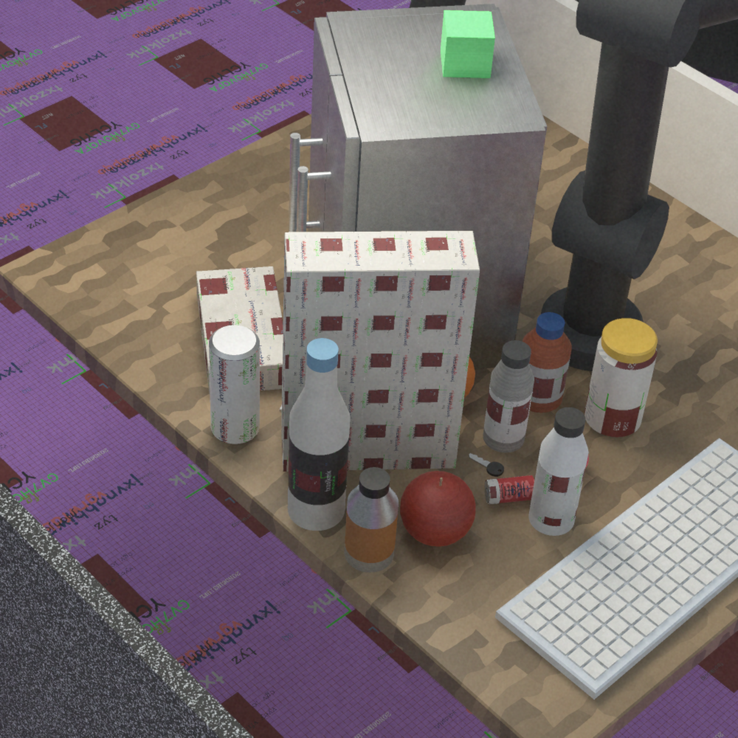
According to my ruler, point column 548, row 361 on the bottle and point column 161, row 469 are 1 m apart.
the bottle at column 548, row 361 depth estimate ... 1.9 m.
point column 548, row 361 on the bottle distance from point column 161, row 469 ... 1 m.
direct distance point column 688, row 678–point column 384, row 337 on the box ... 1 m.
